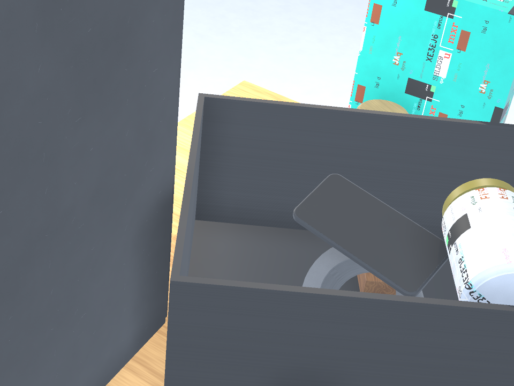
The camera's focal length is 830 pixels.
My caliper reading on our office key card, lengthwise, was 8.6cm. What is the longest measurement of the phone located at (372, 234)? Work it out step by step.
Distance ≈ 80.0 cm
Edges: (312, 191), (434, 275)
Apparent size = √((434 − 312)² + (275 − 191)²) = 148 px
Physical size = distance × apparent size ÷ focal length = 80.0 × 148 ÷ 830 = 14.3 cm
